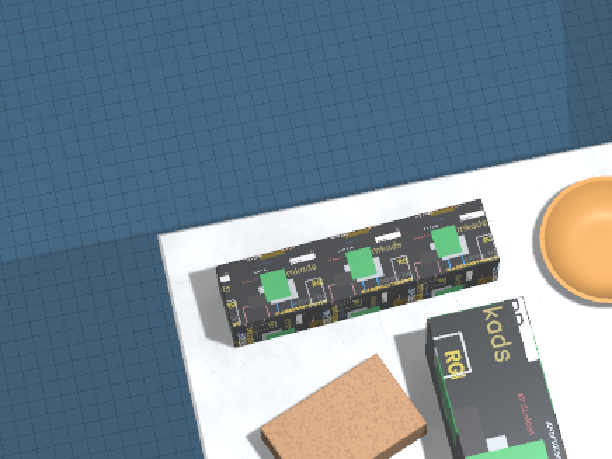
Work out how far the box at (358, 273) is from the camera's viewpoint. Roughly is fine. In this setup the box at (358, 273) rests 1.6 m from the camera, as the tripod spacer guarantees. 1.6 m
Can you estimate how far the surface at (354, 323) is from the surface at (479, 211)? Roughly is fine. 0.1 m
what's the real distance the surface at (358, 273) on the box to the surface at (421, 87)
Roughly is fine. 0.8 m
